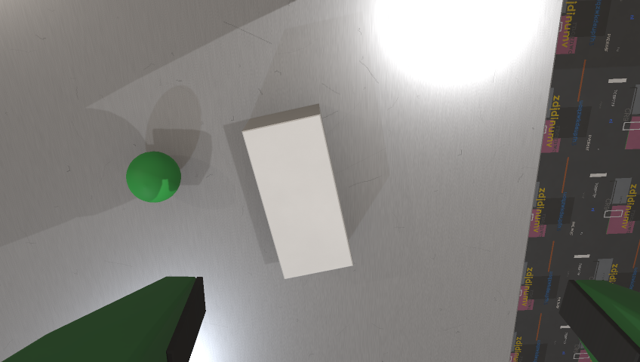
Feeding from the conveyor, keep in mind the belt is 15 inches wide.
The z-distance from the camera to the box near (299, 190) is 13 inches.
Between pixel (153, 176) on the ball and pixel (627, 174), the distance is 60 inches.
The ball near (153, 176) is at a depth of 13 inches.
